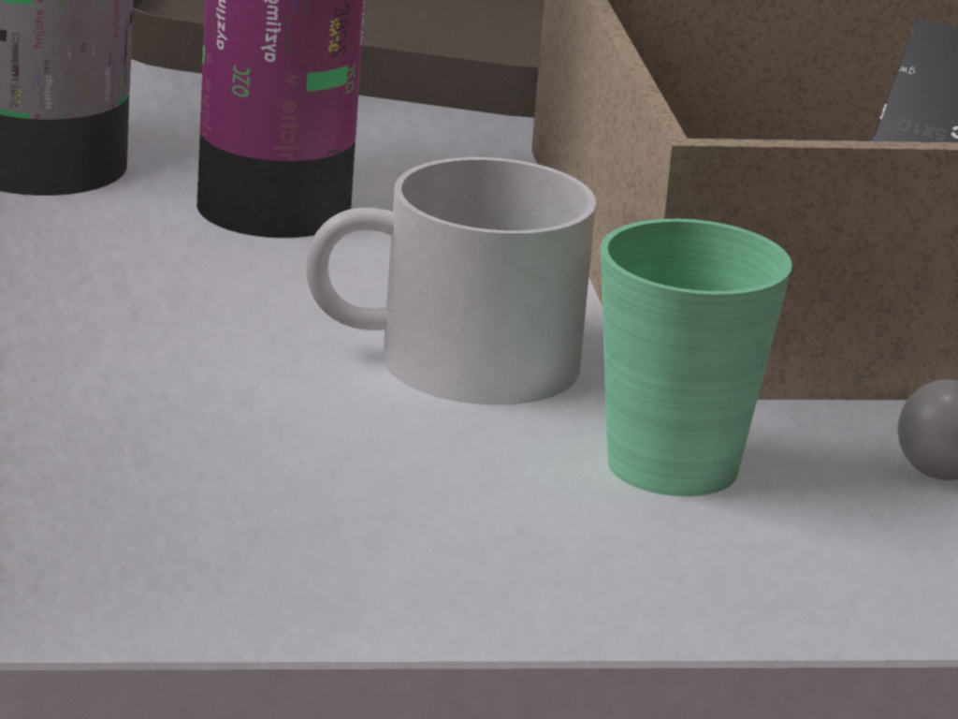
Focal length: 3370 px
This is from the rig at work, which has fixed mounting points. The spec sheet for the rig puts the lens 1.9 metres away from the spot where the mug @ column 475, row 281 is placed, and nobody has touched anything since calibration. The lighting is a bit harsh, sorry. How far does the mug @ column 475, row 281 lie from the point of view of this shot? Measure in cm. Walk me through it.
Distance from the camera = 190.0 cm (given)
There's nothing to calculate: the depth is 190.0 cm.
